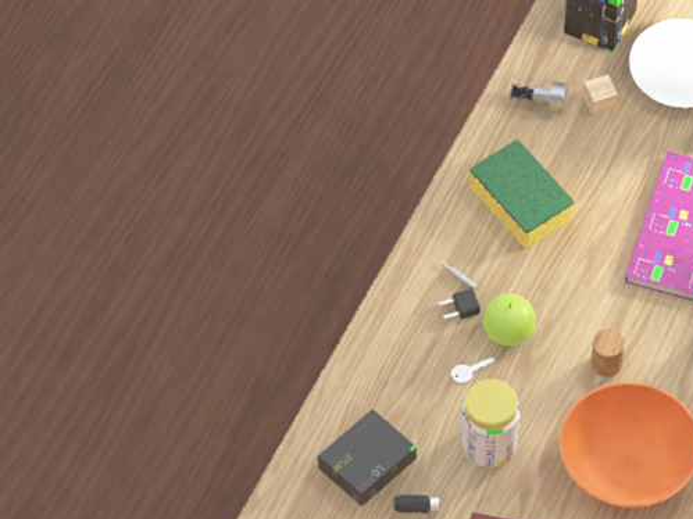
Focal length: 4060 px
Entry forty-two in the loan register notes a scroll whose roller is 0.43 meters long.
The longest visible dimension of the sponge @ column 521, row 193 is 0.12 meters.
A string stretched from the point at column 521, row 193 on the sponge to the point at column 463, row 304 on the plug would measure 0.16 meters.
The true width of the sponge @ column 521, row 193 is 0.08 meters.
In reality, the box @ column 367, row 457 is 0.09 meters wide.
